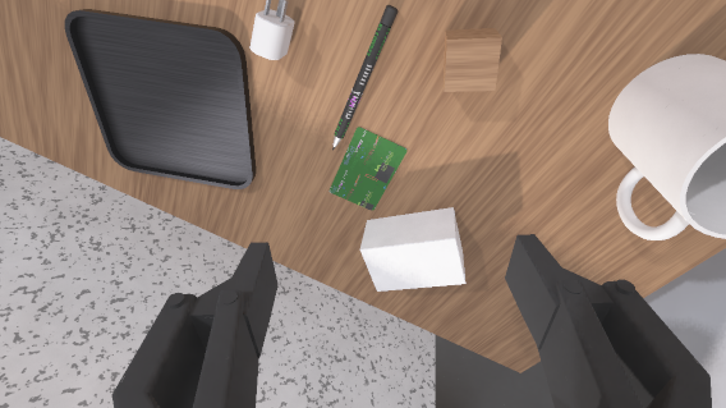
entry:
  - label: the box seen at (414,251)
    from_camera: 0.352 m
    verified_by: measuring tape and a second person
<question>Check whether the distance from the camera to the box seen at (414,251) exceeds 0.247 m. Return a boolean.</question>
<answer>True</answer>
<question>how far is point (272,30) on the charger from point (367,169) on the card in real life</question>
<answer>0.155 m.</answer>
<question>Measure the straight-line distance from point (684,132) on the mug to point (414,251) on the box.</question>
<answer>0.219 m.</answer>
